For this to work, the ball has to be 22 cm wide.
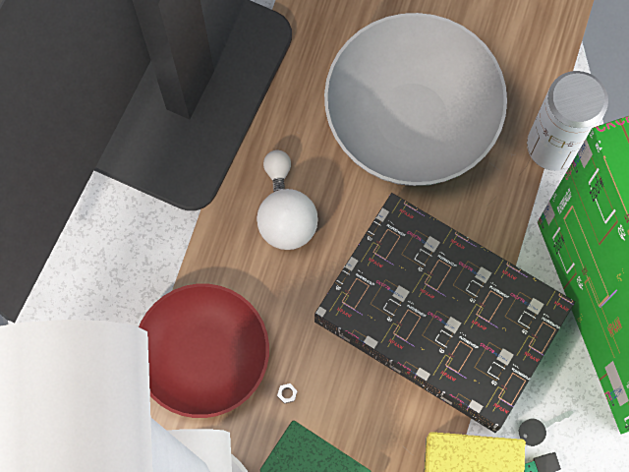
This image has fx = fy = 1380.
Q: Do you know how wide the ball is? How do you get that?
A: Distance ~ 127.6 cm
Endpoints: (266, 198), (308, 240)
Span in the image = sqrt((308 - 266)**2 + (240 - 198)**2) = 59 px
Physical span = distance * span in the image / focal length = 127.6 * 59 / 1380 = 5.5 cm
